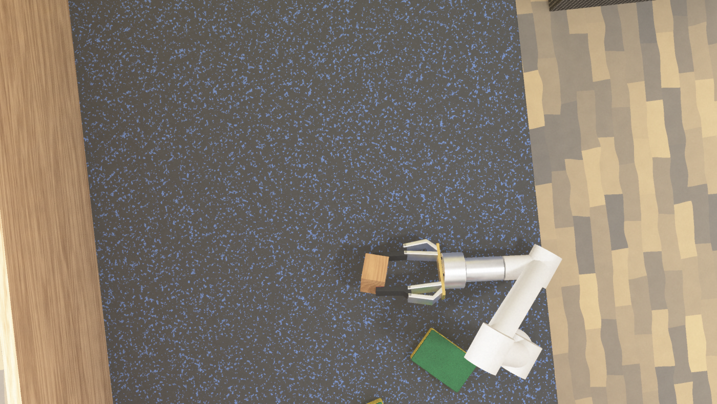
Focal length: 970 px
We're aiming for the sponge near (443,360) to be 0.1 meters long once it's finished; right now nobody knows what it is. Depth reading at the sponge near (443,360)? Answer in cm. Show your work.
Physical size: about 11.4 cm
Opposite edges: (420, 343), (468, 377)
Apparent size = sqrt((468 - 420)^2 + (377 - 343)^2) = 59 px
Depth = focal length * physical size / apparent size = 970 * 11.4 / 59 = 187.4 cm
